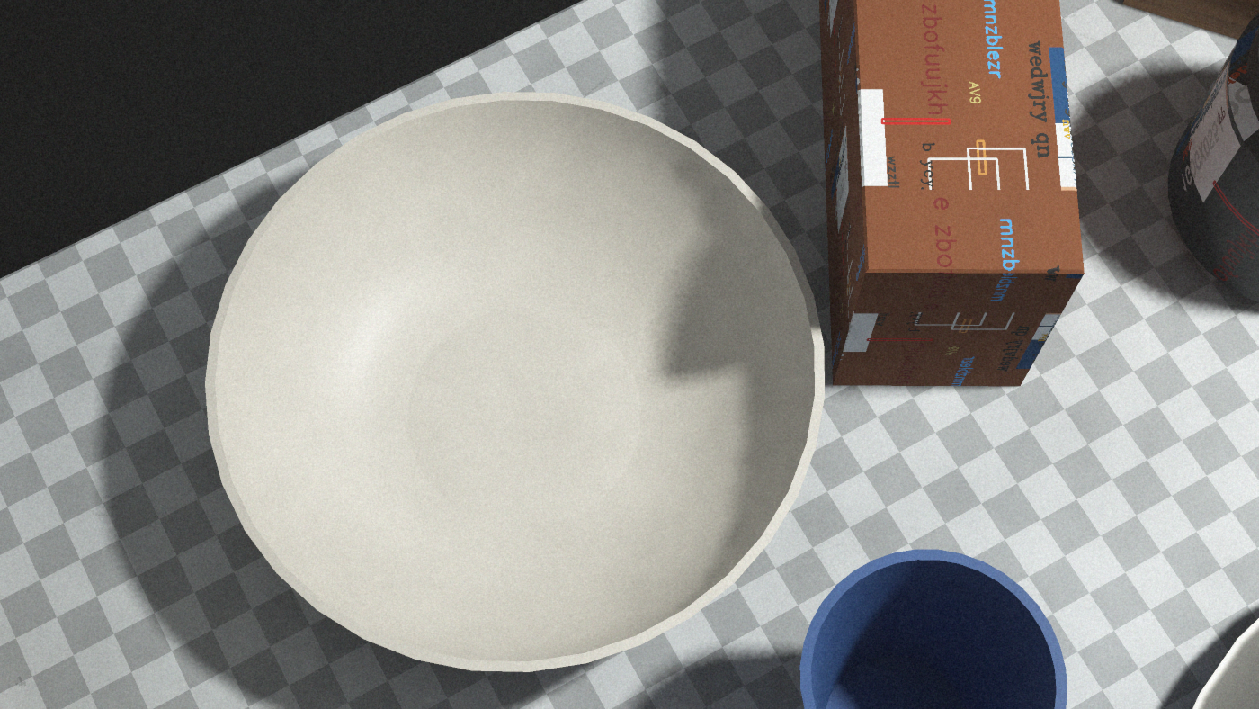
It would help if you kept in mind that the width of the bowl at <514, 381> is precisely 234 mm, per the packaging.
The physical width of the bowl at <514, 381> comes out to 234 mm.
